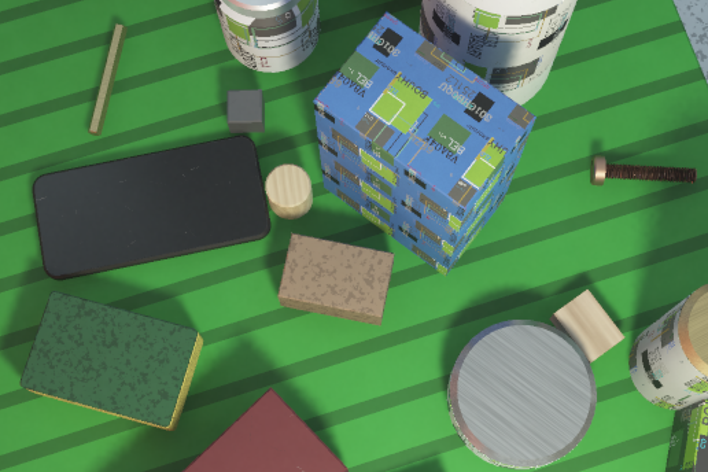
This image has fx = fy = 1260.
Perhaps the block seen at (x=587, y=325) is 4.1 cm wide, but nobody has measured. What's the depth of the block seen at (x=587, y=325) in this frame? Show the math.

Physical size: about 2.5 cm
Edge pixels: (573, 338), (605, 313)
Size in pixels = sqrt((605 - 573)^2 + (338 - 313)^2) = 41 px
Depth = focal length * physical size / size in pixels = 1260 * 2.5 / 41 = 76.8 cm
